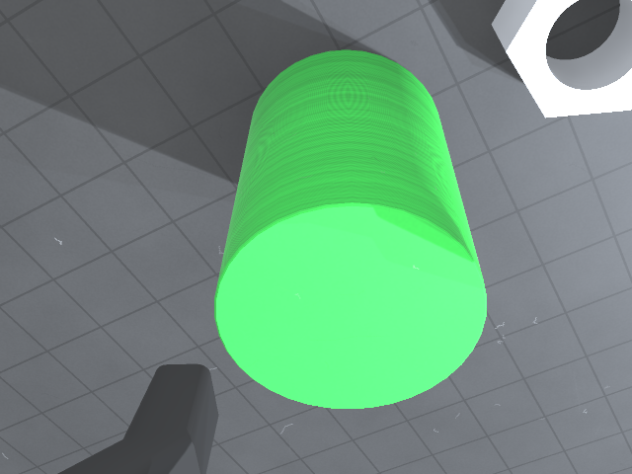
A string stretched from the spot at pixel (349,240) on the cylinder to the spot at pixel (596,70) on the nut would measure 3.8 inches.
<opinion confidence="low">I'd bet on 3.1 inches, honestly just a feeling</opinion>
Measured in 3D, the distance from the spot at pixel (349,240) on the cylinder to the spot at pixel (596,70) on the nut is 3.8 inches.
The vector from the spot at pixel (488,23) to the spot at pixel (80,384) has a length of 7.8 inches.
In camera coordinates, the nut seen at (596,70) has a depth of 7.4 inches.
